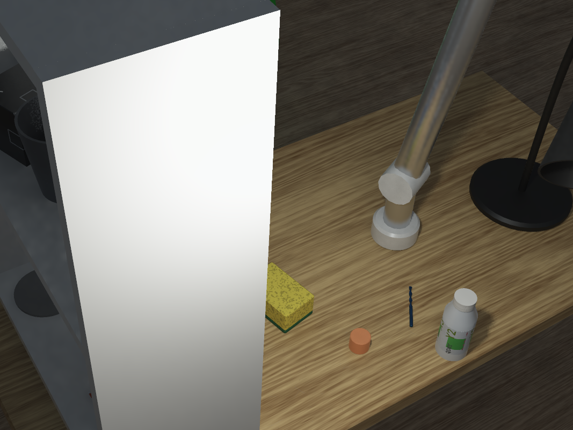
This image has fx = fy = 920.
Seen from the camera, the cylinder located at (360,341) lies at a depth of 49.1 in.
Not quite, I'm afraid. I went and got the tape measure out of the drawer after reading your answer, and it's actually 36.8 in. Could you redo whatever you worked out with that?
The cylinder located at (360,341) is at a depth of 36.8 in.
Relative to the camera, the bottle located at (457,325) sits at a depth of 35.6 in.
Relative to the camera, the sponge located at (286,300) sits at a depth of 37.5 in.
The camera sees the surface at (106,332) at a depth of 24.2 in.
